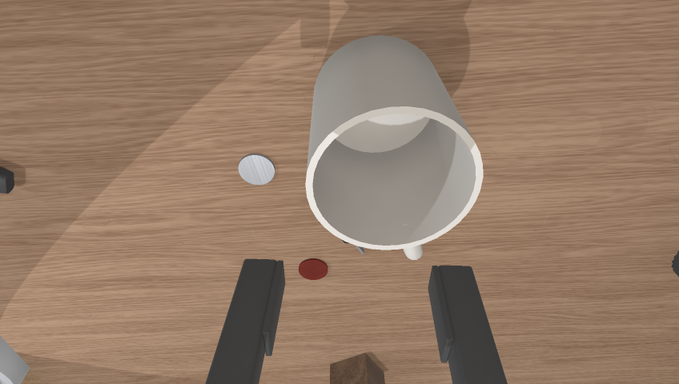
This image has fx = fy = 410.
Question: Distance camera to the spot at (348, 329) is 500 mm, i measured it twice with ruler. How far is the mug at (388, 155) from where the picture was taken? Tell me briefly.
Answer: 336 mm.

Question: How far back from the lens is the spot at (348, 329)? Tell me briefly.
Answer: The depth is 500 mm.

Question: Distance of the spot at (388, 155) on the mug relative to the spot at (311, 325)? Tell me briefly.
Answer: It comes to 257 mm.

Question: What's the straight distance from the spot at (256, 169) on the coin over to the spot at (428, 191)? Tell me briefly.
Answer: I get 153 mm.

